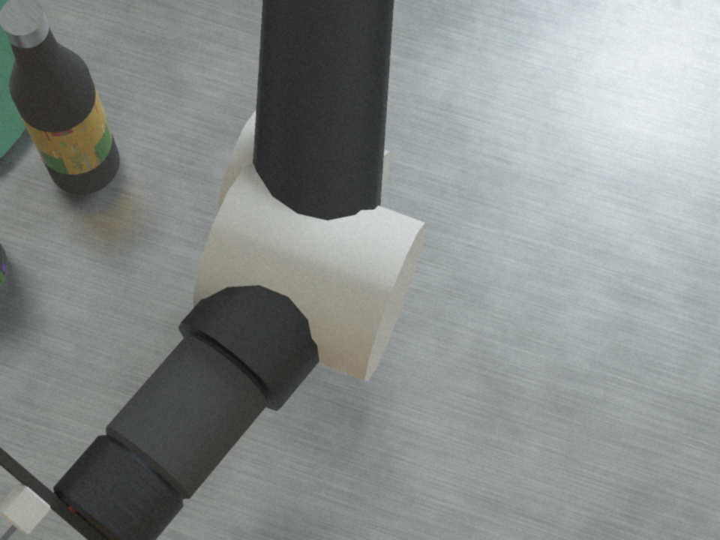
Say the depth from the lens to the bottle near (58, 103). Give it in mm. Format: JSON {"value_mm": 990}
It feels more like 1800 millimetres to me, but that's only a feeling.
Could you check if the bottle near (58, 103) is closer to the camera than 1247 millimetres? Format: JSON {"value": true}
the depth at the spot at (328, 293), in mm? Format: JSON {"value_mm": 698}
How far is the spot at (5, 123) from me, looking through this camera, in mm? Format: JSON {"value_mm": 1137}
